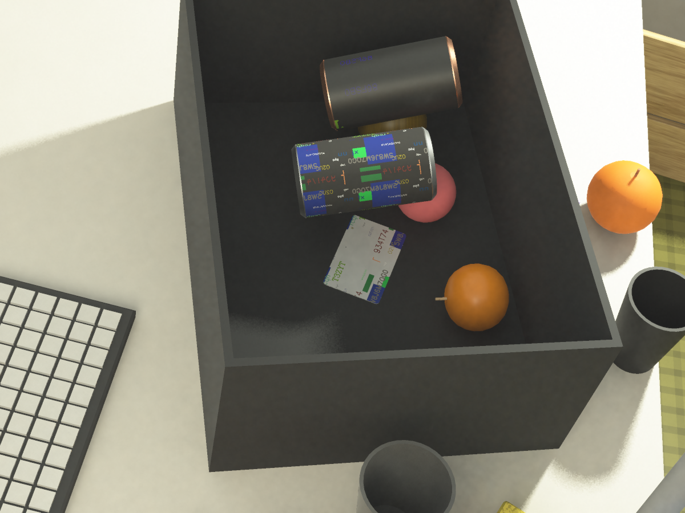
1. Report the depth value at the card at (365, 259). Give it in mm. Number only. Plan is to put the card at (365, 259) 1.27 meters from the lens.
1194
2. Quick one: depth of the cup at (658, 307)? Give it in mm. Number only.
1164
